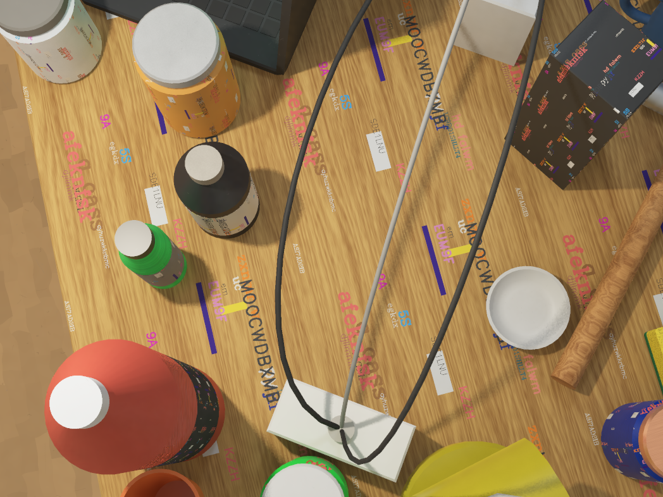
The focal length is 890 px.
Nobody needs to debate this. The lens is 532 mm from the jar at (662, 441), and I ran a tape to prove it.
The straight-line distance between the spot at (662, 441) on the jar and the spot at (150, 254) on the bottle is 336 mm.
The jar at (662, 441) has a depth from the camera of 532 mm.
